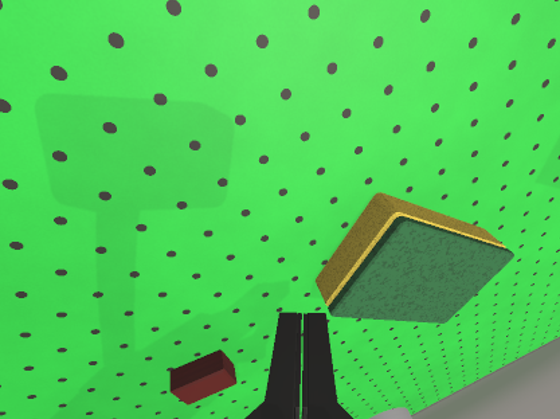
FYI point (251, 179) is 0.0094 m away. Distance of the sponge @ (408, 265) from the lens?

approx. 0.164 m

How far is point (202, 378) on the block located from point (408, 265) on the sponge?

approx. 0.142 m

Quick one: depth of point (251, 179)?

I think there's been a mix-up: it looks like 0.141 m, not 0.0094 m.

